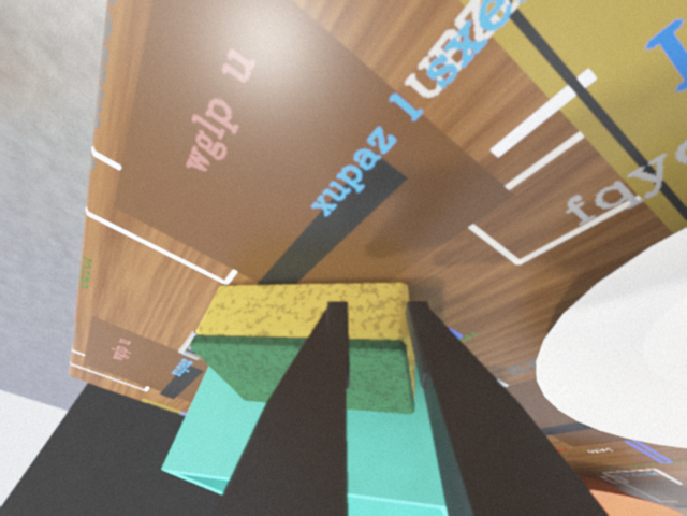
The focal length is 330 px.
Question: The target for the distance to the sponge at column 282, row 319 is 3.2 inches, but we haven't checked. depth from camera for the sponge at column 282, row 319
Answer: 5.7 inches

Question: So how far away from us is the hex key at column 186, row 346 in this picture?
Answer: 8.9 inches

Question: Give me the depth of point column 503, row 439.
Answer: 3 inches

